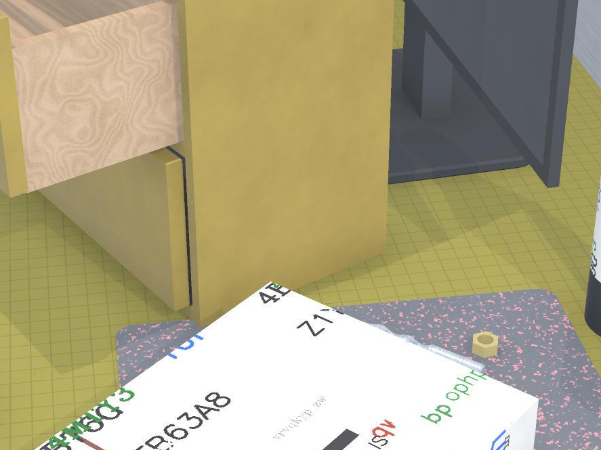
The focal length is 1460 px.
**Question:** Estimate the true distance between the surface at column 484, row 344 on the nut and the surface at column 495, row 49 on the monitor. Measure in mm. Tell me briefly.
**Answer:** Looks like 201 mm.

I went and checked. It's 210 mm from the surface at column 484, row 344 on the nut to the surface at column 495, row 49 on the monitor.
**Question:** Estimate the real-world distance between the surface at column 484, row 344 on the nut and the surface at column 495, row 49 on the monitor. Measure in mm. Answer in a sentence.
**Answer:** It's 210 mm.

